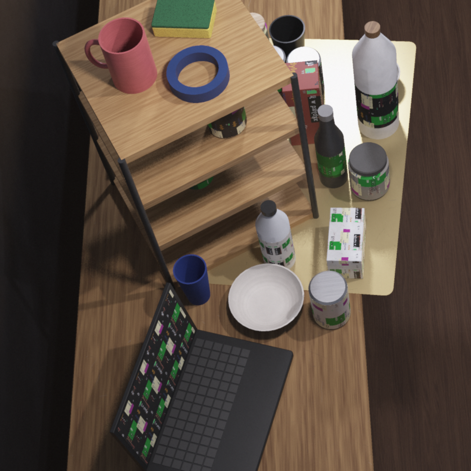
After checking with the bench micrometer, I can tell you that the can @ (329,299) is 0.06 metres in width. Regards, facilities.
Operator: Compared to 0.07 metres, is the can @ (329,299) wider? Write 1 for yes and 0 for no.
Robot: 0
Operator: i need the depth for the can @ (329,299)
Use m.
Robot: approx. 1.84 metres
